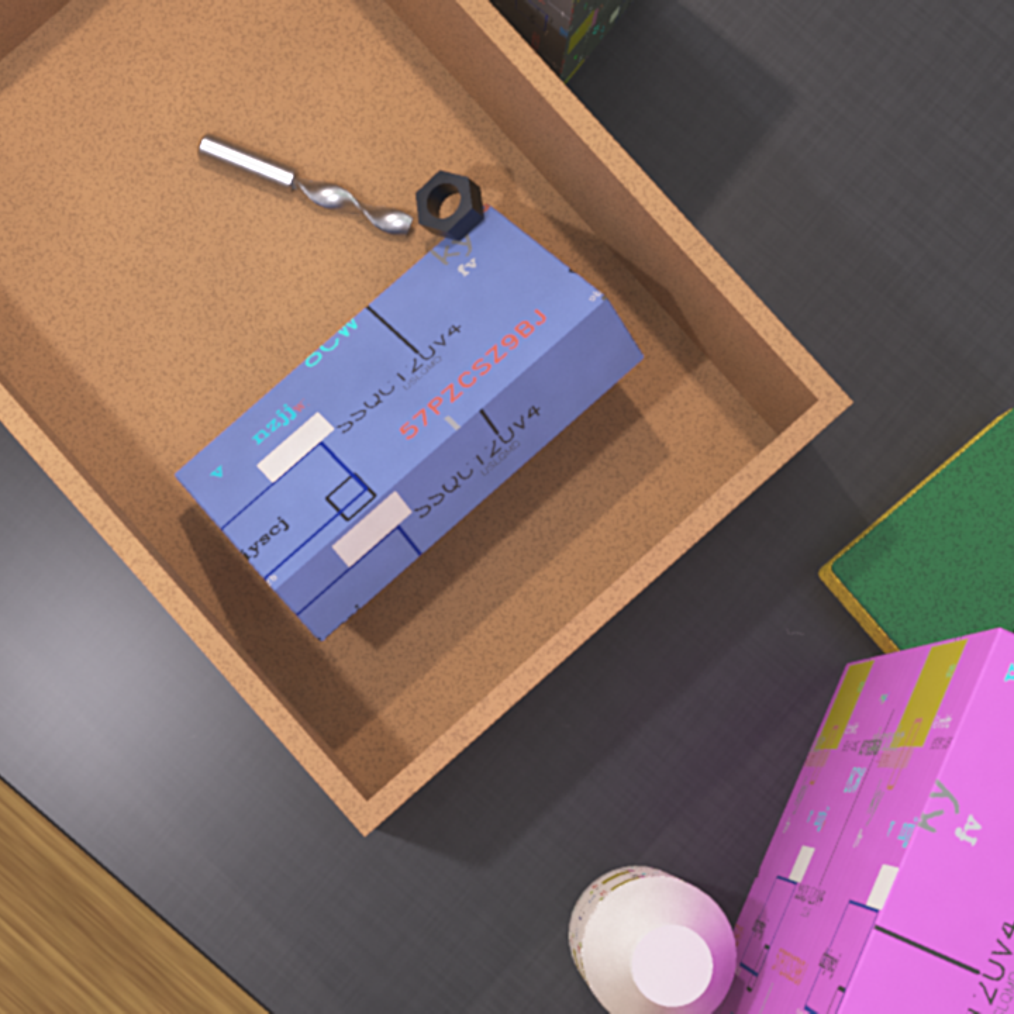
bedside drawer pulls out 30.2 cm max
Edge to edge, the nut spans 2.8 cm.
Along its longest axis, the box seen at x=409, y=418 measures 18.1 cm.
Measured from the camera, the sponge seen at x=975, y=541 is 108.4 cm away.
